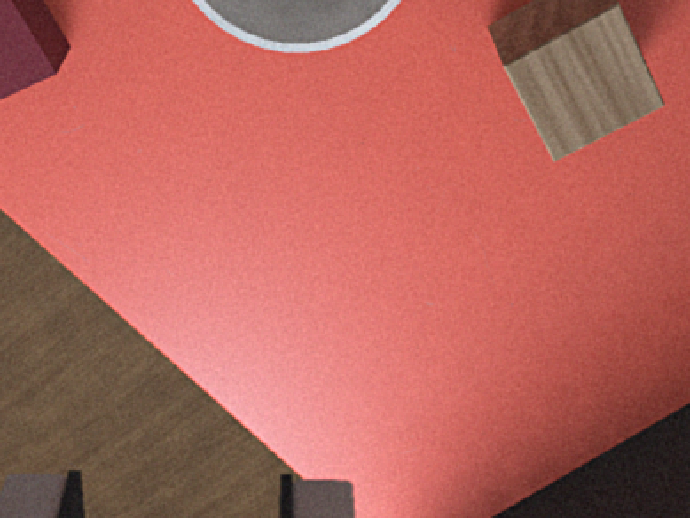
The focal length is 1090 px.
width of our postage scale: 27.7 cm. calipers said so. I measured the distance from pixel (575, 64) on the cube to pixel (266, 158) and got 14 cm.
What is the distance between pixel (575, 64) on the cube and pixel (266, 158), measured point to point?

14 cm

